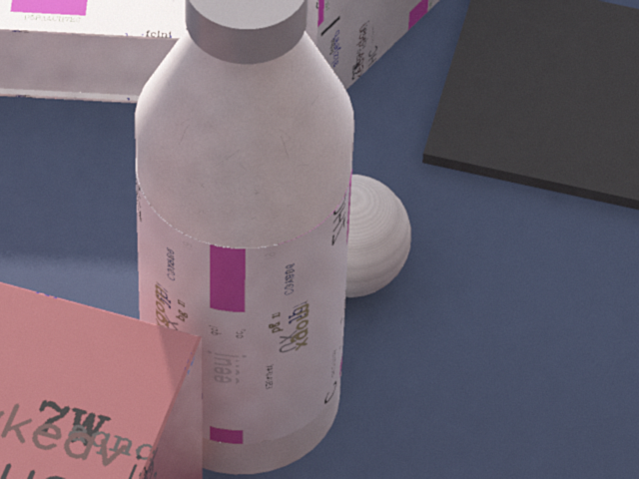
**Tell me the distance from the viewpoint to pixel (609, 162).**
roughly 1030 millimetres

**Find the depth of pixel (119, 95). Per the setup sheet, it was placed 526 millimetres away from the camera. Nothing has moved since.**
526 millimetres

